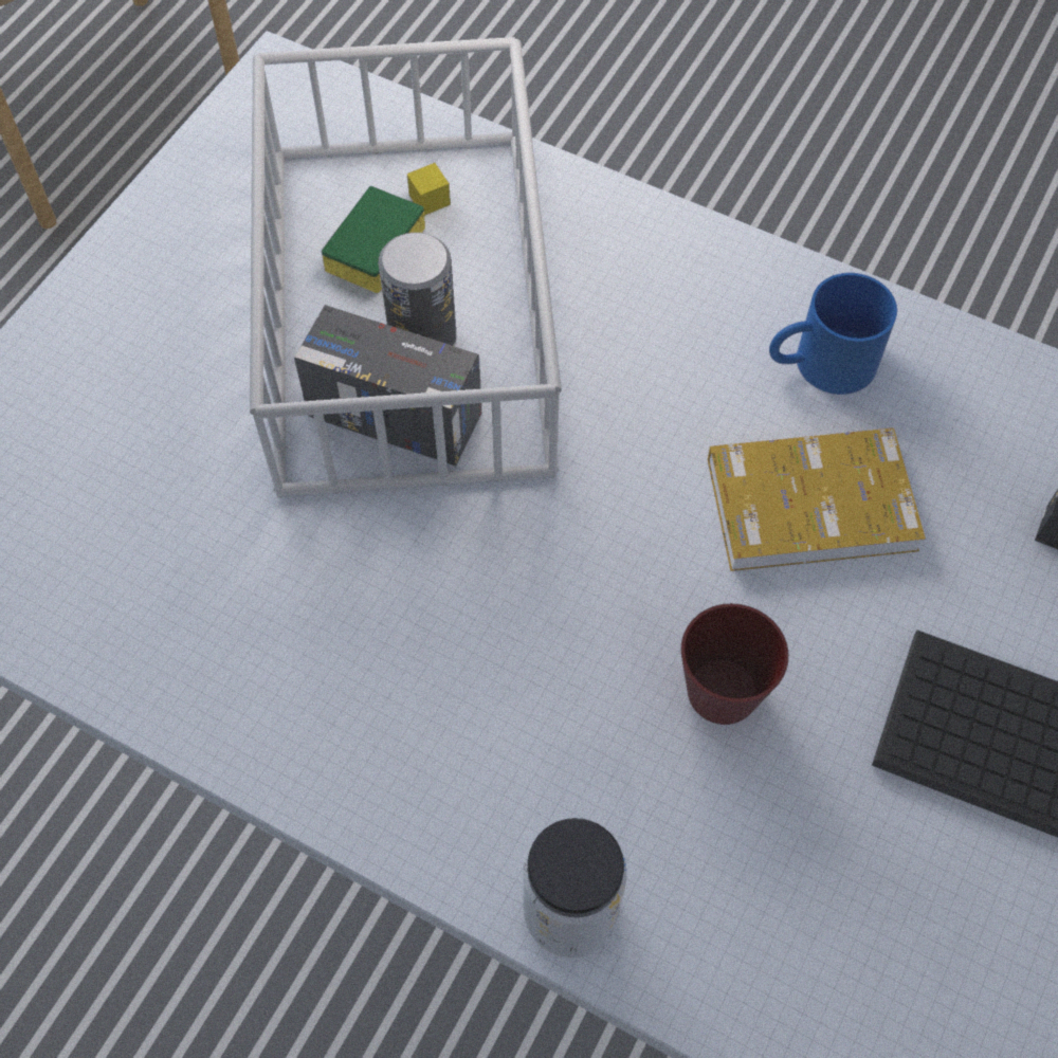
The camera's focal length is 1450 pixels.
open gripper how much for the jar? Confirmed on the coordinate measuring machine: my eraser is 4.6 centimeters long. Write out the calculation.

Distance from the camera: about 103.0 cm
Edges: (524, 887), (624, 887)
Size in the image = 624 - 524 = 100 px
Actual size = distance from the camera * size in the image / focal length = 103.0 * 100 / 1450 = 7.1 cm
